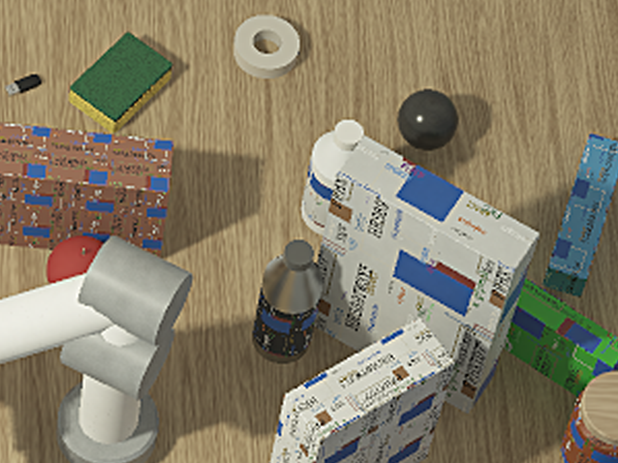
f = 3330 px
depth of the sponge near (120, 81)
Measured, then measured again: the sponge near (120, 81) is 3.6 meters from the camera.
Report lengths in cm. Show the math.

Depth = 360.0 cm, as given
So the depth is 360.0 cm.
